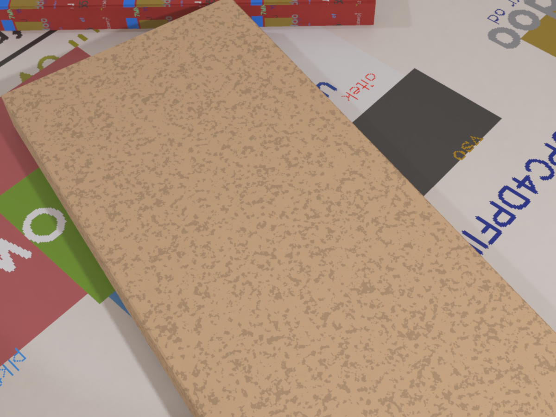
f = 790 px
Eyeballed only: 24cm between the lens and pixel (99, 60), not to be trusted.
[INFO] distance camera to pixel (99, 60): 36.2cm.
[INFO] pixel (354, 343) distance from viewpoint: 27.5cm.
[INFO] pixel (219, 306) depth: 28.5cm.
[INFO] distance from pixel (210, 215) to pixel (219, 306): 4.1cm.
